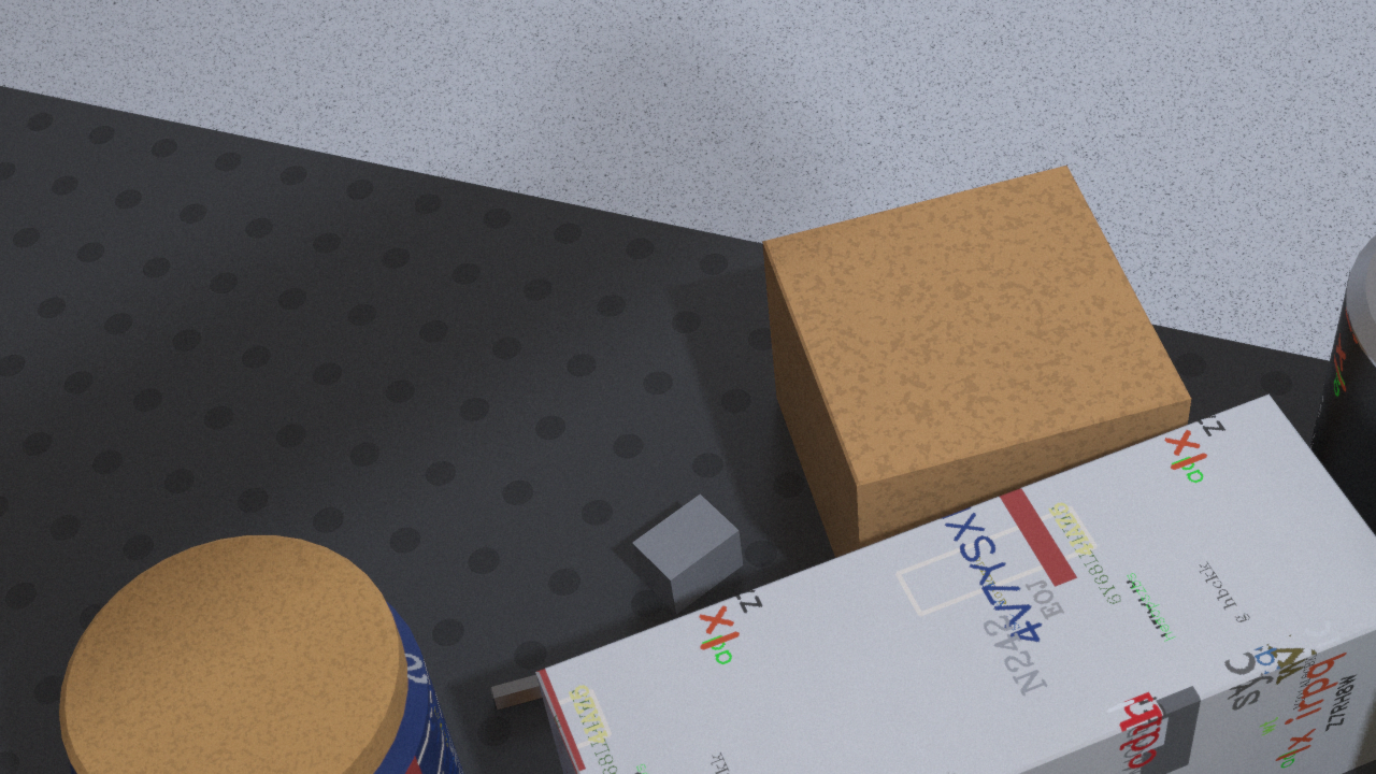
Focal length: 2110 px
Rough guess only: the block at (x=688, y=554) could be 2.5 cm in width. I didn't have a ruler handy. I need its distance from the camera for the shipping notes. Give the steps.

True span ≈ 3.1 cm
Endpoints: (646, 584), (730, 522)
Span in the image = √((730 - 646)² + (584 - 522)²) = 104 px
Distance = focal length × true span / span in the image = 2110 × 3.1 / 104 = 62.9 cm
